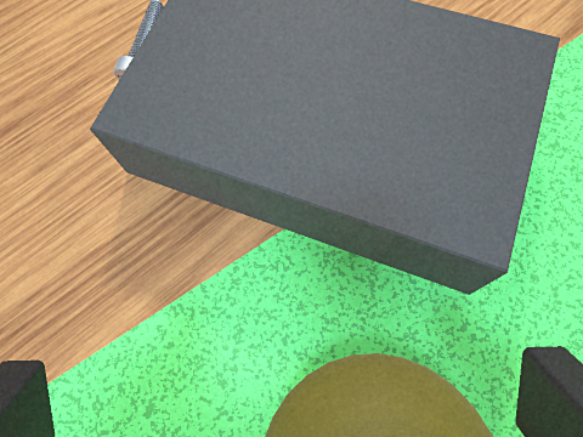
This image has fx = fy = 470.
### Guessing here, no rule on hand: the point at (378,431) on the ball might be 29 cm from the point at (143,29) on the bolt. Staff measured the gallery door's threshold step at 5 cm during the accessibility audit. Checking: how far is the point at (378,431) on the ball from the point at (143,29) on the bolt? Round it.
Roughly 22 cm in a straight line.

